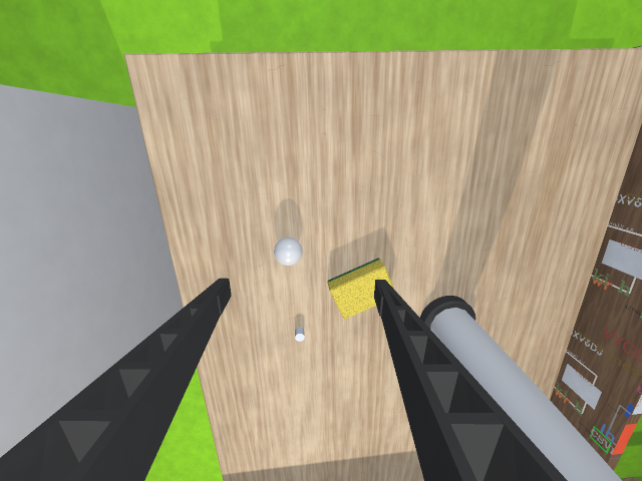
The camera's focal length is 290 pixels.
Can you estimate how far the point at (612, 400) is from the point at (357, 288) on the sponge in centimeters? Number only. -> 47
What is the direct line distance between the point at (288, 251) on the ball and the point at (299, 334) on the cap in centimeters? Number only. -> 15.4
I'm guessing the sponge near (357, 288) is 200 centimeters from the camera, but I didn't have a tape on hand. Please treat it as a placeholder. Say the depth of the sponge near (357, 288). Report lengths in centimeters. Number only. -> 42.3
